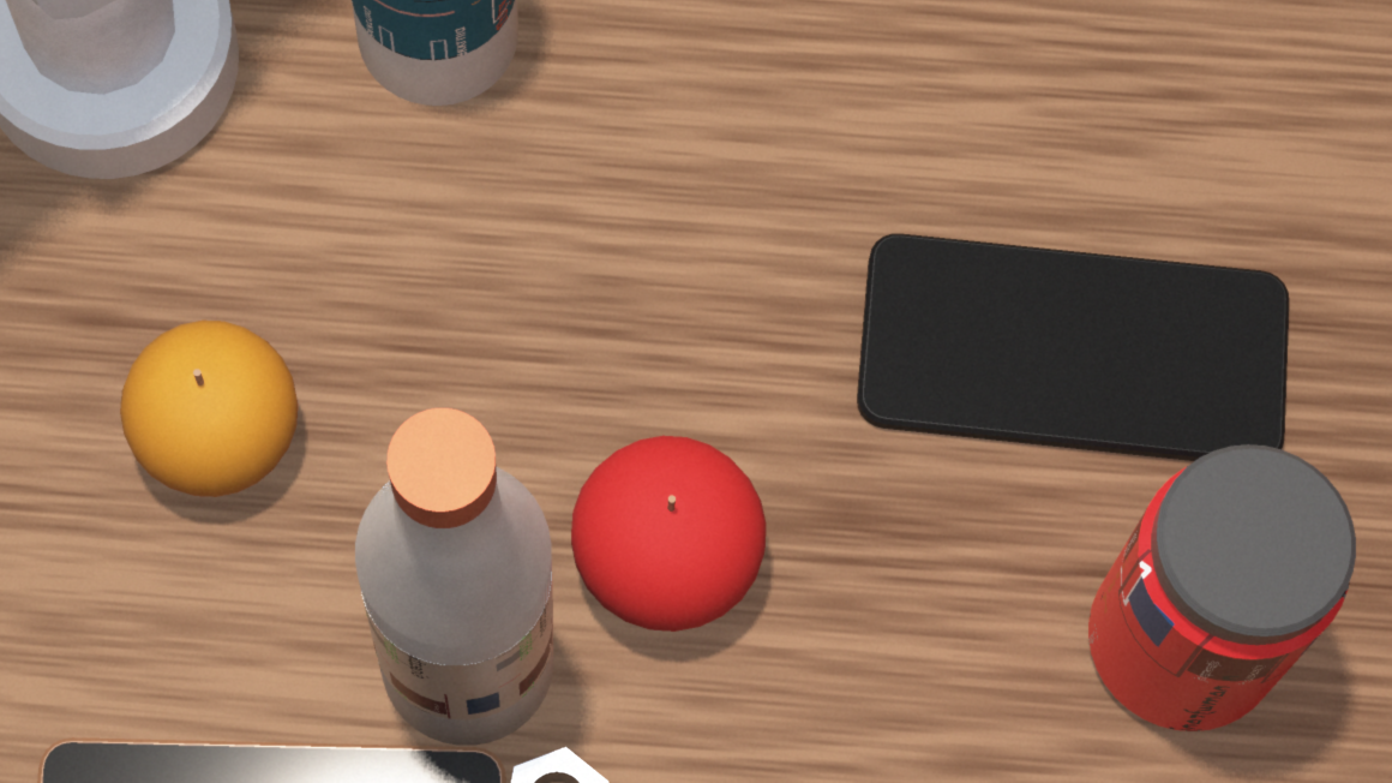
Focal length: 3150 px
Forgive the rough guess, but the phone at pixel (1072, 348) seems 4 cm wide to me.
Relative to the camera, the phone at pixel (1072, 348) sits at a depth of 112 cm.
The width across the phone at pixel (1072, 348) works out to 7 cm.
